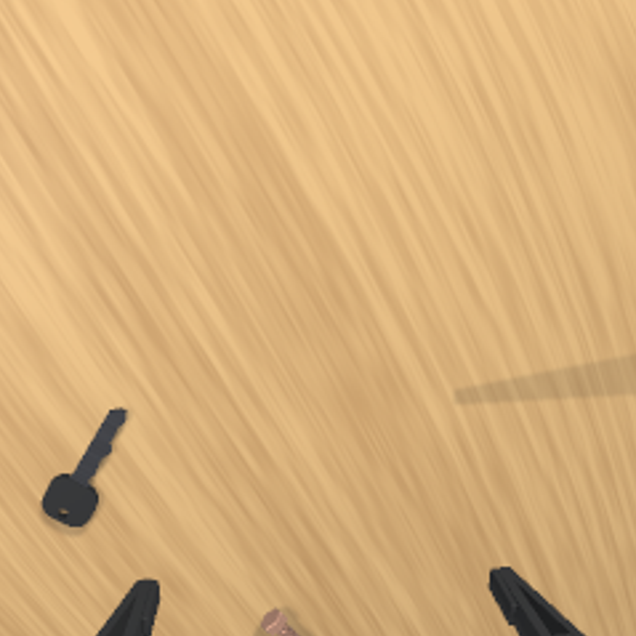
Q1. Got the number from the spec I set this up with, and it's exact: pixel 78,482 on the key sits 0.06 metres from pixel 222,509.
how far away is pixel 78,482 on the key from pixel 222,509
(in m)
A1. 0.06

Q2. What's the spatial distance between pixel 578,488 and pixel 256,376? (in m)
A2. 0.15

